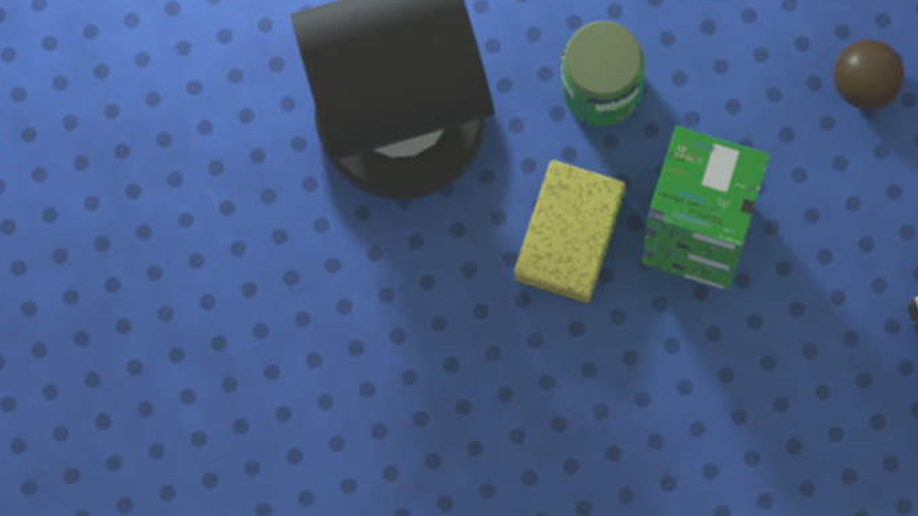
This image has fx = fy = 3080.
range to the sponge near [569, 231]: 2.41 meters
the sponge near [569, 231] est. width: 0.06 meters
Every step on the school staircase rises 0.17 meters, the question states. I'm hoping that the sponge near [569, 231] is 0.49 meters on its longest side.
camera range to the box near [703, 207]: 2.25 meters
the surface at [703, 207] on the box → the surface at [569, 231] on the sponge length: 0.18 meters
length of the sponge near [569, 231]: 0.1 meters
